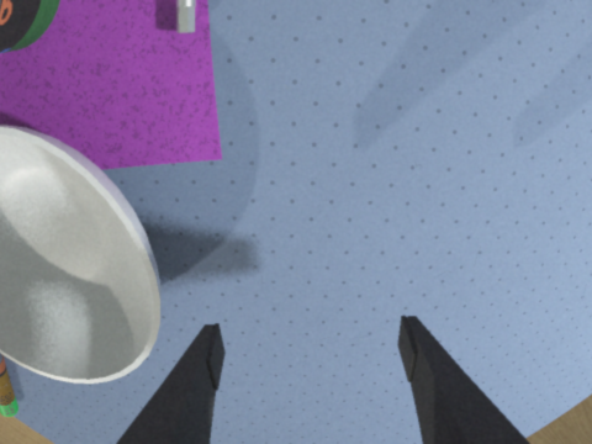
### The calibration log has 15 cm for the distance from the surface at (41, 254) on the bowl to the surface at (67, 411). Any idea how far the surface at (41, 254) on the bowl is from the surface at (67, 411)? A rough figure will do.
15 cm

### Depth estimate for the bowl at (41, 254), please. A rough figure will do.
18 cm

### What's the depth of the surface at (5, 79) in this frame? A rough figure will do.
14 cm

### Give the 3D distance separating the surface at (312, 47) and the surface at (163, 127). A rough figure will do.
7 cm

